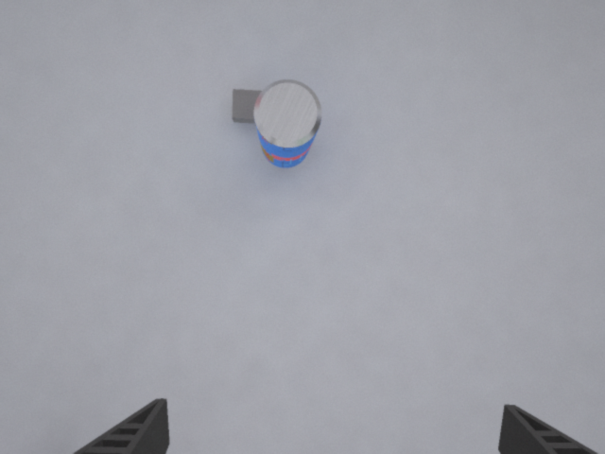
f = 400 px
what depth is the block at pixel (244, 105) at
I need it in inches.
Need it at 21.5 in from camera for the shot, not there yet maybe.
around 16.4 in
